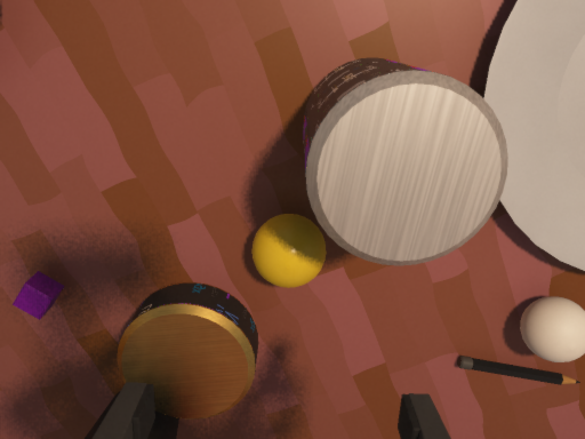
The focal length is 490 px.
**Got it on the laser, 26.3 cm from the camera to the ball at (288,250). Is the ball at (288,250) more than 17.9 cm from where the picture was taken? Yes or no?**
yes

